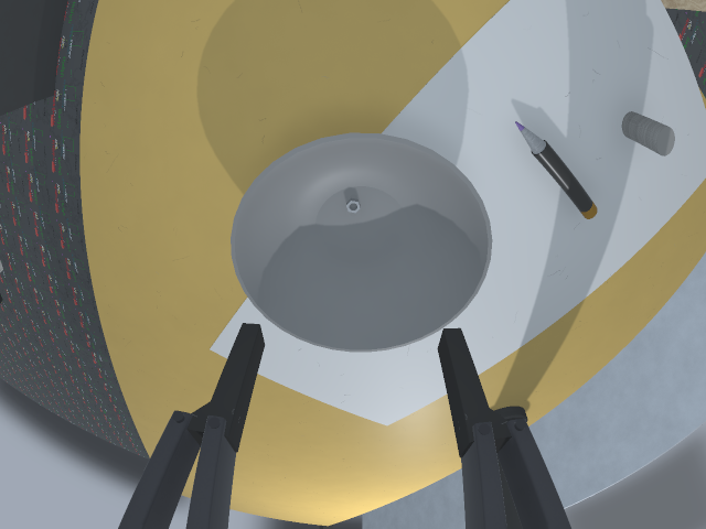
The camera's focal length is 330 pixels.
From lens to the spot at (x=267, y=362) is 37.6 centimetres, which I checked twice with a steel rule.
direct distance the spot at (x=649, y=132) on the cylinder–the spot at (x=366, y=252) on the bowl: 26.3 centimetres.
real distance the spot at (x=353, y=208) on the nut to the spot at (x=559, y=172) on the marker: 16.8 centimetres.
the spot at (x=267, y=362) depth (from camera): 37.6 centimetres.
